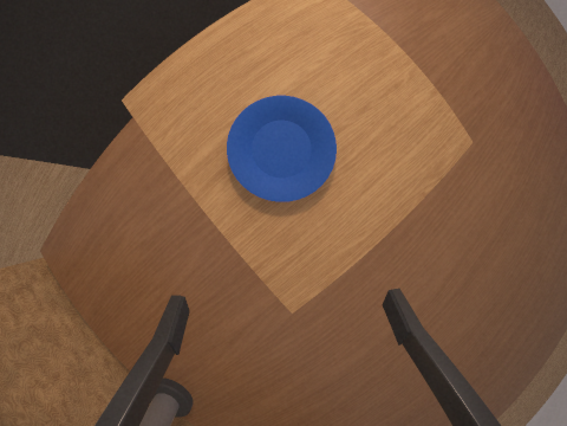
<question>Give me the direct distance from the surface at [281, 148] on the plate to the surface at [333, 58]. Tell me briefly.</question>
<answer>~6.5 inches</answer>
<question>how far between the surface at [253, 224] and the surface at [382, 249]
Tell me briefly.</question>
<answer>The distance is about 7.2 inches.</answer>
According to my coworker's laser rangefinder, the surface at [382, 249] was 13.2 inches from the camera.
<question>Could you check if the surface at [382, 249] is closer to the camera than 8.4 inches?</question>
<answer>No</answer>
